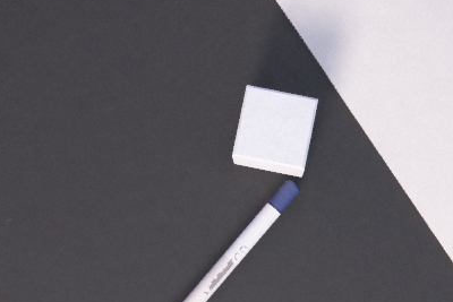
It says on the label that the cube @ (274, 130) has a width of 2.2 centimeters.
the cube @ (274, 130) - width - 2.2 centimeters
